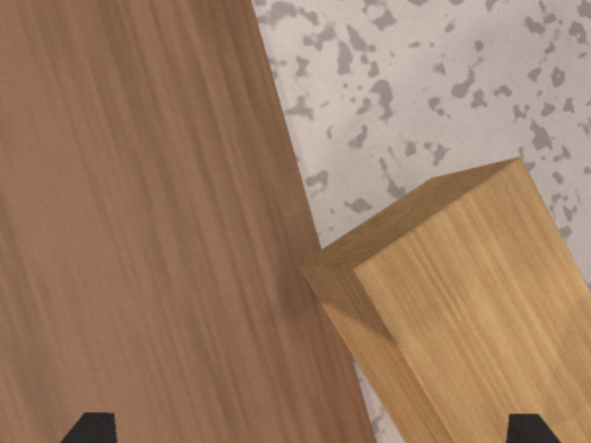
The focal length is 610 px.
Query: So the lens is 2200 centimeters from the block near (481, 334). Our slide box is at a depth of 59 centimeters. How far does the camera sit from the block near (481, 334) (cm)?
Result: It looks closer to 14.1 centimeters, so I'd double-check that 2200 centimeters.
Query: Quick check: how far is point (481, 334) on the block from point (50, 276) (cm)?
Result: Roughly 11.1 centimeters
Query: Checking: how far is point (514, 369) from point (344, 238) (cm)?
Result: Roughly 6 centimeters
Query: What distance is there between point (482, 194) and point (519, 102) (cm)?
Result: Roughly 7.6 centimeters
